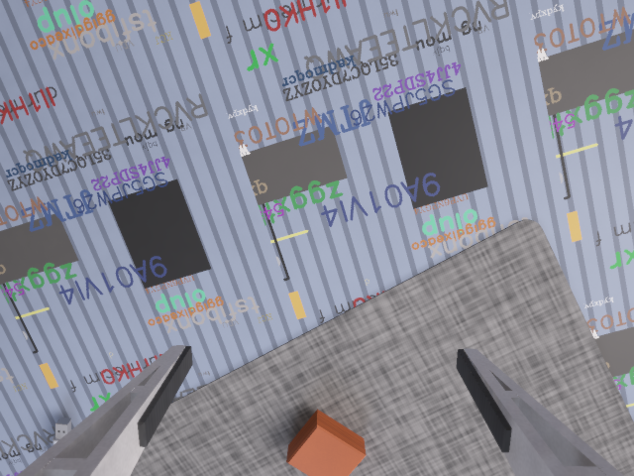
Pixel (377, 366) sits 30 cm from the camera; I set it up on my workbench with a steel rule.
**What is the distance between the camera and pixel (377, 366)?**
30 cm

